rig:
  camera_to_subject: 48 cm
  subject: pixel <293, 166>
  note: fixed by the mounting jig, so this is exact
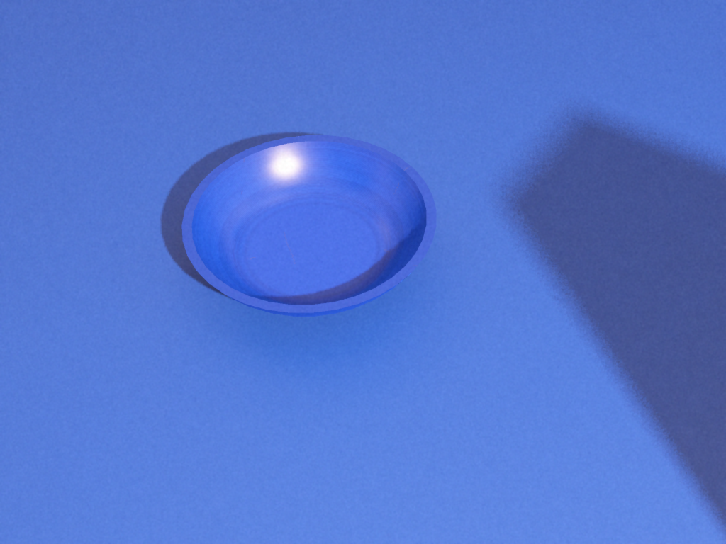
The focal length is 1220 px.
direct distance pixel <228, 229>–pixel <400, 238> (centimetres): 6.6
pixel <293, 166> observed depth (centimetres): 48
